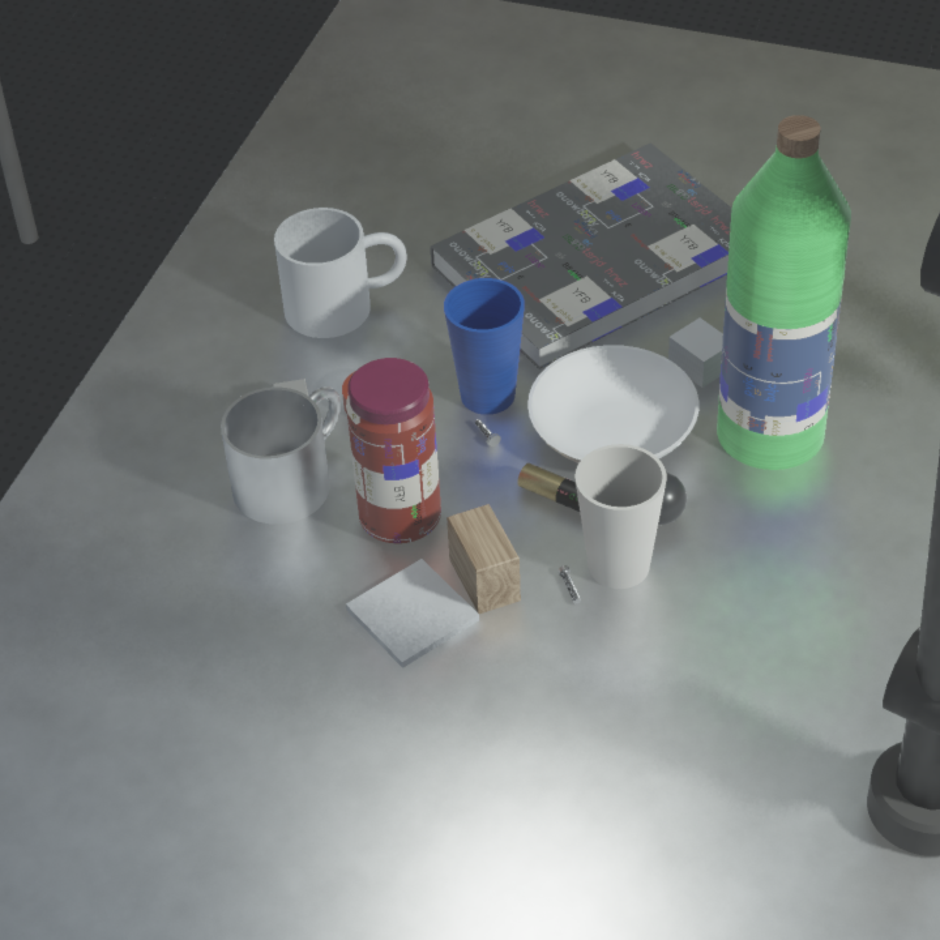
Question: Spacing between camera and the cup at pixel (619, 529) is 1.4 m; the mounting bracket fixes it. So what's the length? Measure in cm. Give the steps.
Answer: Distance ≈ 140.0 cm (as stated)
Edge pixels: (621, 444), (621, 588)
Span in the image = 588 − 444 = 144 px
Focal length ≈ 2070 px
Physical span = distance × span in the image / focal length = 140.0 × 144 / 2070 = 9.7 cm
